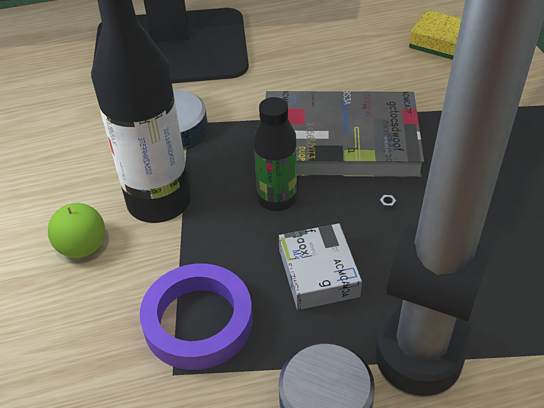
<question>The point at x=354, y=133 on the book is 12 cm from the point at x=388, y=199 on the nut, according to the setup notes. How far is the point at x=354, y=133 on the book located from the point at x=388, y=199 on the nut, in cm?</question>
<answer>12 cm</answer>
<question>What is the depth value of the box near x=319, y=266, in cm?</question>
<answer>~86.7 cm</answer>
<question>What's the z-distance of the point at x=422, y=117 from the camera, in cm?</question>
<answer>~110.3 cm</answer>
